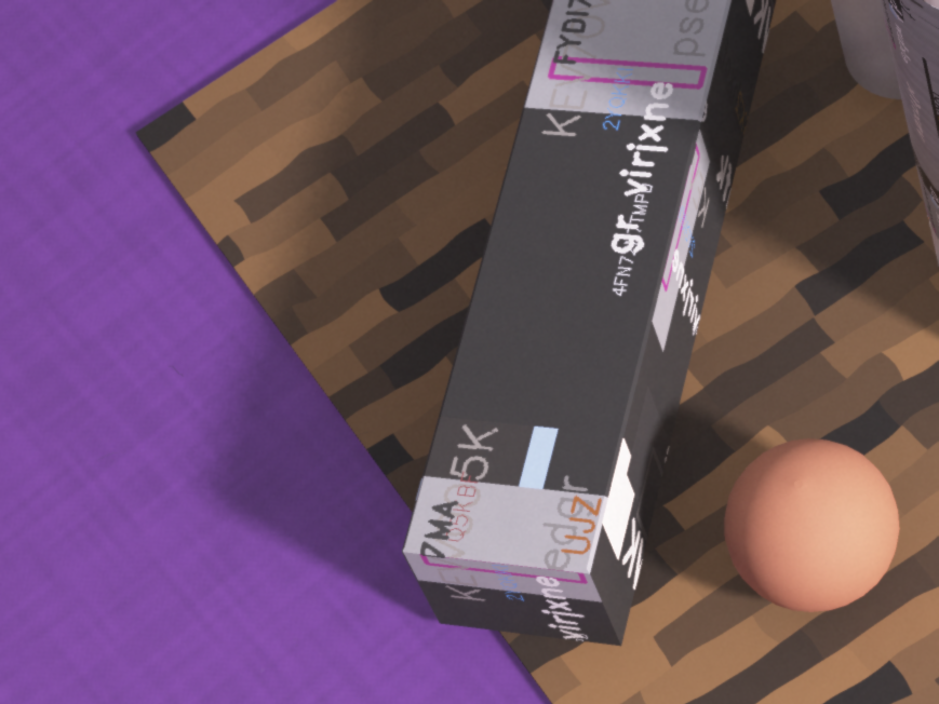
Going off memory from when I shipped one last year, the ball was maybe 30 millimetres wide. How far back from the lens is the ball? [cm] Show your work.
Actual span ≈ 3.9 cm
Opposite edges: (750, 586), (872, 464)
Span in pixels = √((872 - 750)² + (586 - 464)²) = 173 px
Focal length ≈ 3550 px
Depth = focal length × actual span / span in pixels = 3550 × 3.9 / 173 = 80.0 cm
